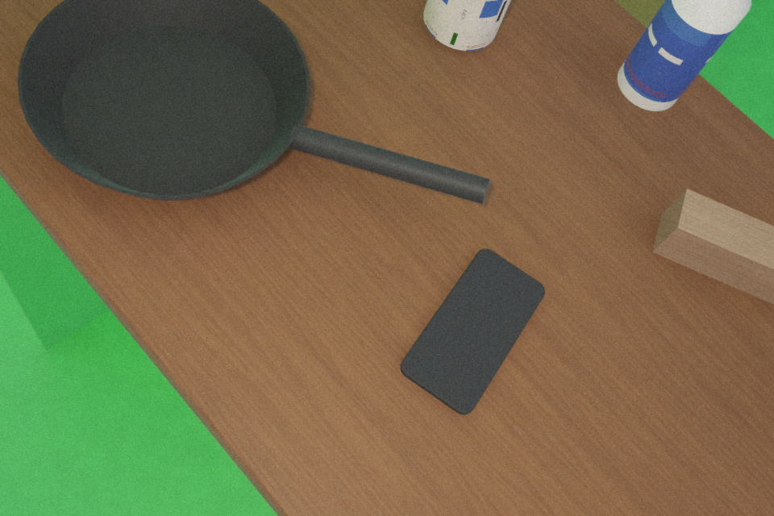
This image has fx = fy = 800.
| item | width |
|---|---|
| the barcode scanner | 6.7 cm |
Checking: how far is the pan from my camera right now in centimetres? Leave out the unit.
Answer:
72.4
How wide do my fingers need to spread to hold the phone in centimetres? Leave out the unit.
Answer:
6.8
